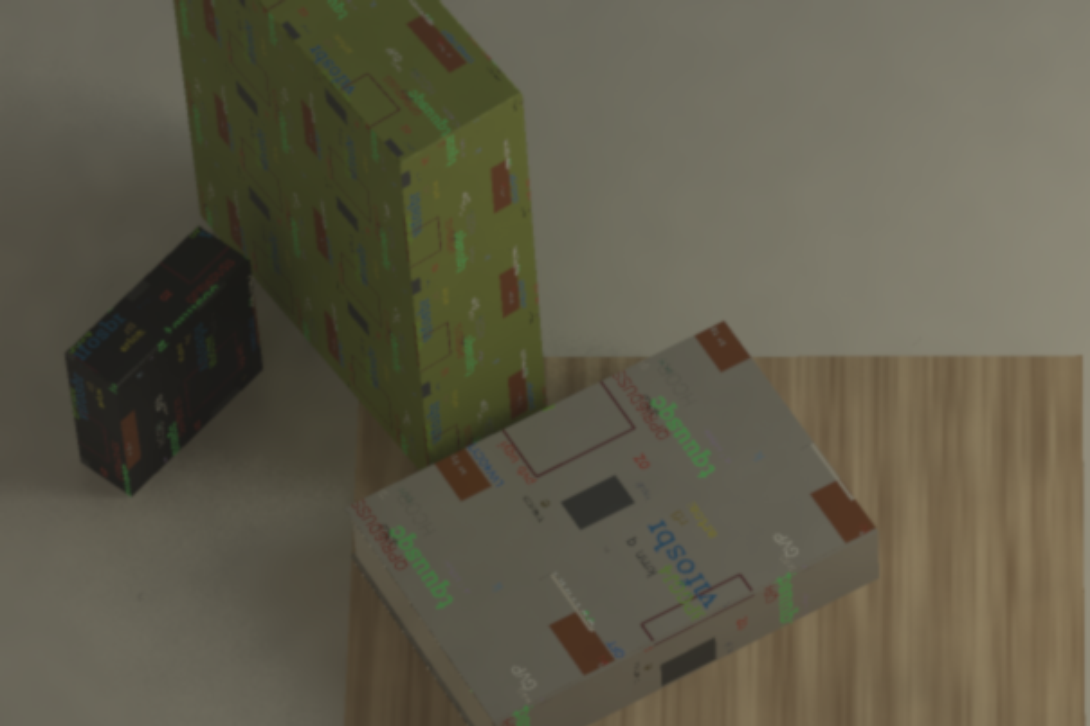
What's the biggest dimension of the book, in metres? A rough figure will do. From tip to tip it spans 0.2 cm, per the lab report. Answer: Roughly 0.2 m. The 0.2 cm figure must have the wrong number or unit.
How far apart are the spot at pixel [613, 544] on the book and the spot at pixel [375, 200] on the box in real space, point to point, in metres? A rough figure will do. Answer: approximately 0.2 m
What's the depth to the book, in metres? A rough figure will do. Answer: approximately 3.8 m
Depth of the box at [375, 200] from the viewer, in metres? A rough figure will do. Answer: approximately 3.7 m
